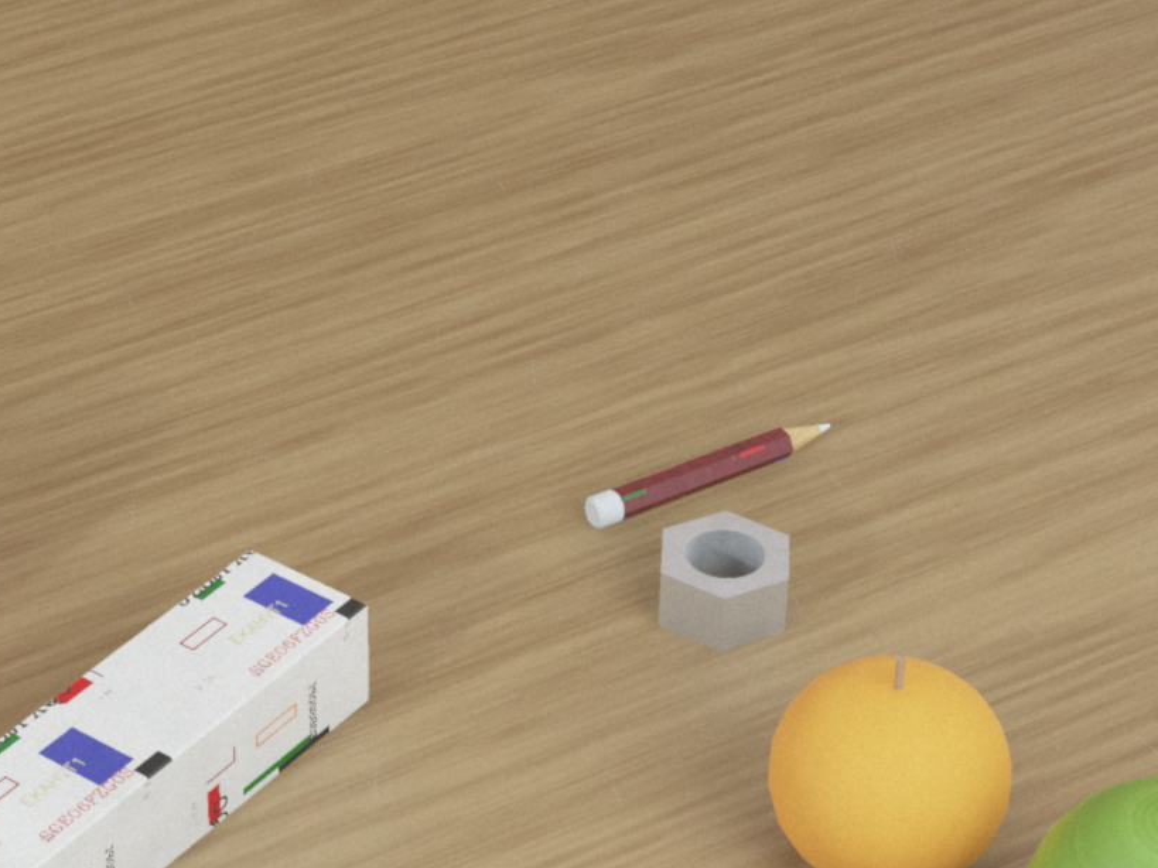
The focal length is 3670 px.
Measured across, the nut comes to 3.8 cm.
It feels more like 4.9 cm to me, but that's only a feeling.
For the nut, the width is 3.8 cm.
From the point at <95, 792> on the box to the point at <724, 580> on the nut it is 21.5 cm.
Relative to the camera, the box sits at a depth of 99.8 cm.
